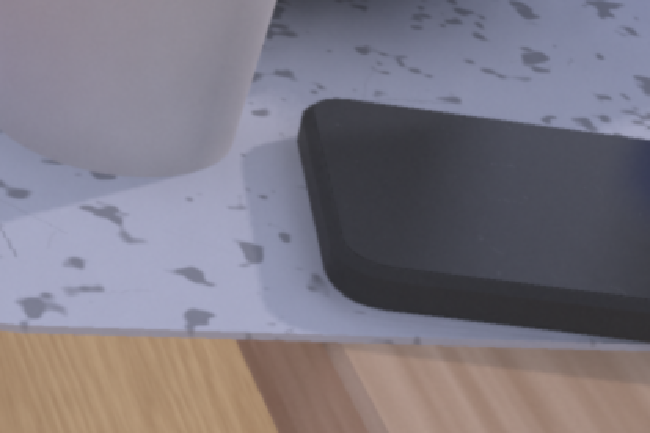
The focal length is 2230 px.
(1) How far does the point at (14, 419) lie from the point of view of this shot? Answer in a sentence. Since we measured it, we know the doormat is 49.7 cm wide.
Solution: The distance between the lens and the point at (14, 419) is 177.3 cm.
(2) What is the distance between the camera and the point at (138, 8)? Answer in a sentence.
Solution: The depth of the point at (138, 8) is 38.1 cm.
